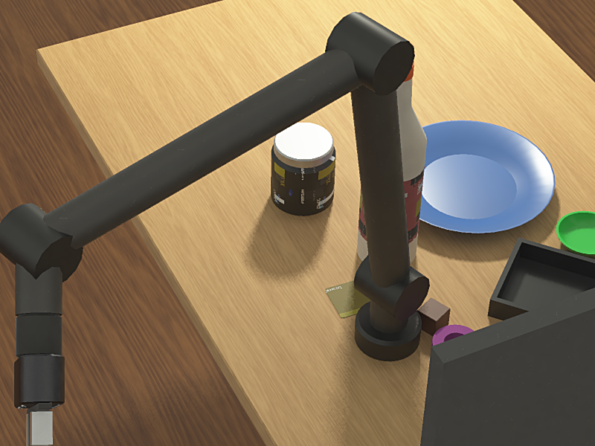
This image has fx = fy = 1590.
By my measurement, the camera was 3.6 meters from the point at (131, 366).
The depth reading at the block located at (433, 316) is 2.34 meters.
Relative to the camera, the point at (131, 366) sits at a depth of 3.6 meters.
